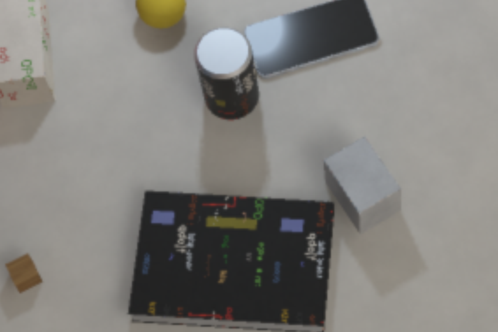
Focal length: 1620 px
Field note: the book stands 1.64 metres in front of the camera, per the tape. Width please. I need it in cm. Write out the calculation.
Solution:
Distance = 164.0 cm, as given
Edge pixels: (227, 327), (235, 198)
Span in the image = sqrt((235 - 227)**2 + (327 - 198)**2) = 129 px
Actual span = distance * span in the image / focal length = 164.0 * 129 / 1620 = 13.1 cm
